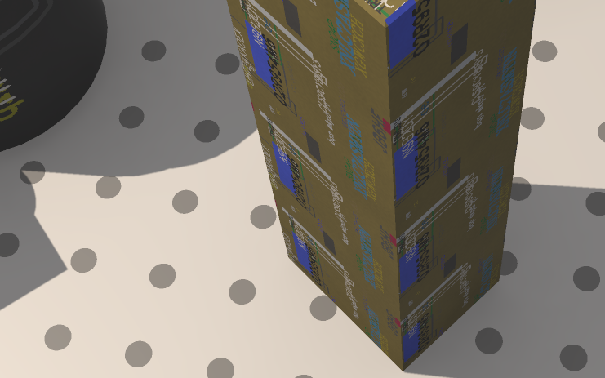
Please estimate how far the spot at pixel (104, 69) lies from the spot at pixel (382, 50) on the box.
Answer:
0.215 m
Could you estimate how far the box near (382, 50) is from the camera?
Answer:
0.22 m
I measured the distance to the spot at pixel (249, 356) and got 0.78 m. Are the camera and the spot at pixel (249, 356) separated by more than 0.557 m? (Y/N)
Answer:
Y
